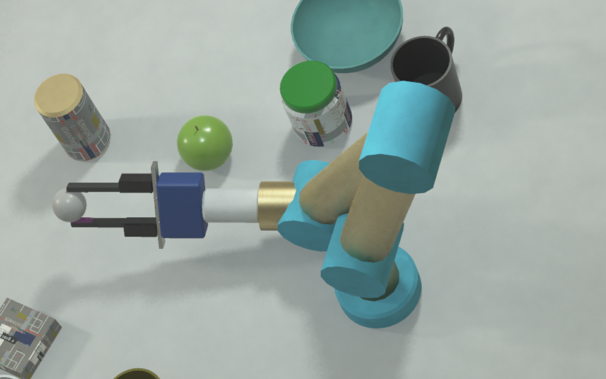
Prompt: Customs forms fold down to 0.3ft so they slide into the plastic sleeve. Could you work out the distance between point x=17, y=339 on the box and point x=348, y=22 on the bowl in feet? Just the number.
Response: 2

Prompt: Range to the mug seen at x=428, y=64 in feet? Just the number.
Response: 7.2

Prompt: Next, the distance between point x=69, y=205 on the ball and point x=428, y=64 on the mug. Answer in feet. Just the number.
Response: 1.6

